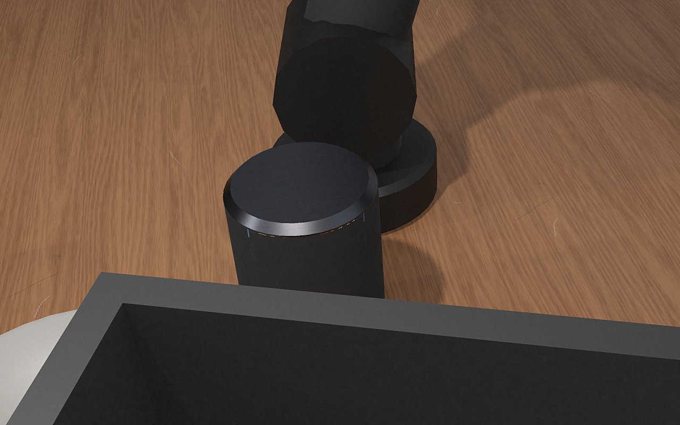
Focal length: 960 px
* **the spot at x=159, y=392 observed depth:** 24.6 cm
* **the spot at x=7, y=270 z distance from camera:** 59.1 cm
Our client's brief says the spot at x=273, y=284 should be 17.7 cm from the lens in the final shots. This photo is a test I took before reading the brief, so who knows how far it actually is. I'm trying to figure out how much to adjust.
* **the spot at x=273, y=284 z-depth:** 44.8 cm
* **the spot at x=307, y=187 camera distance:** 44.9 cm
